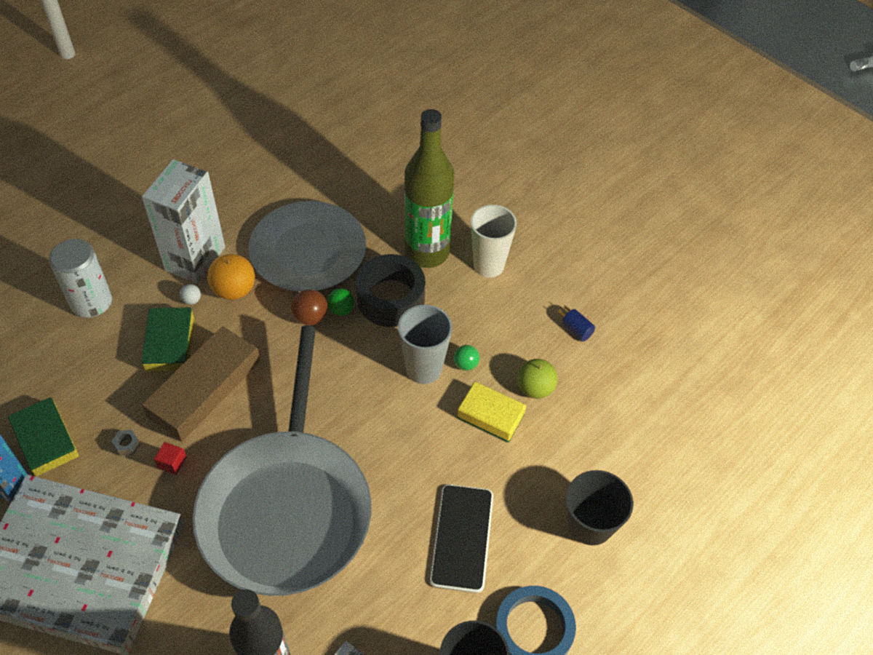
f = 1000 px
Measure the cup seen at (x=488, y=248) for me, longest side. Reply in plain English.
Roughly 0.12 m at its longest.
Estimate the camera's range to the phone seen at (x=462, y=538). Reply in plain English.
Approximately 1.37 m.
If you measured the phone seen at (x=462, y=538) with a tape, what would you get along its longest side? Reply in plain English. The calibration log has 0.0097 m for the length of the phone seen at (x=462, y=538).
Roughly 0.15 m. The 0.0097 m figure must have the wrong number or unit.
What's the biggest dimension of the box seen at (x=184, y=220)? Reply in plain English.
around 0.2 m
